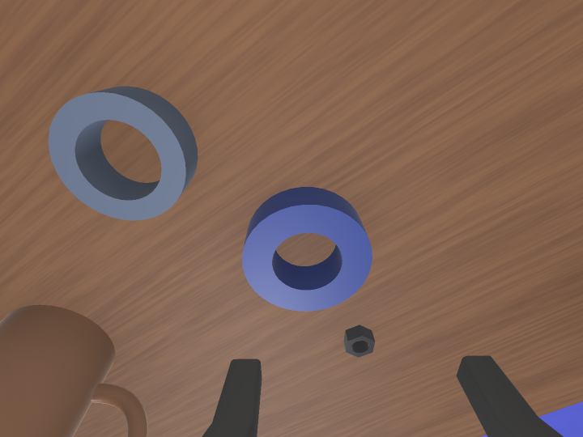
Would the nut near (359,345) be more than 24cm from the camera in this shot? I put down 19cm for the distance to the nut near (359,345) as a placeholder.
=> No
